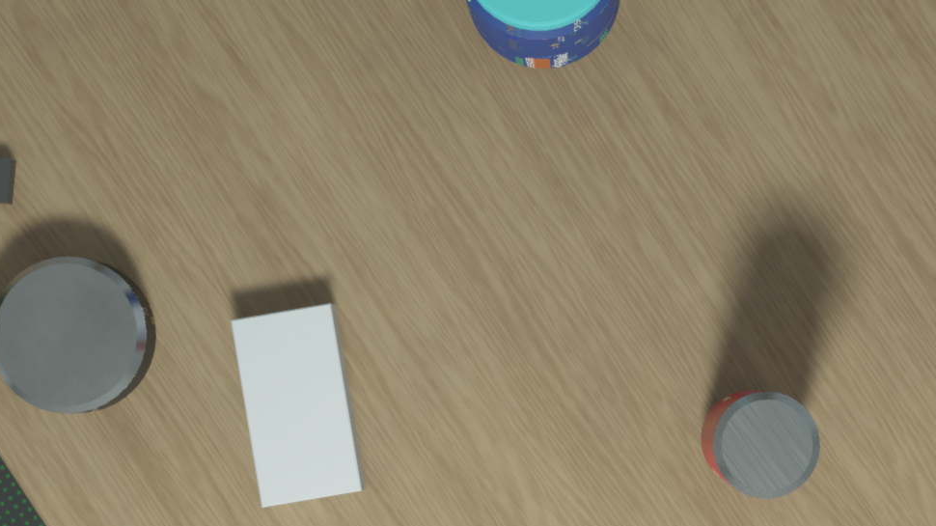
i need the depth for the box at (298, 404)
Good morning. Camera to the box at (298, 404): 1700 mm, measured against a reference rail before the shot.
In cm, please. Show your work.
Distance = 170.0 cm (from the question)
Answer: 170.0 cm
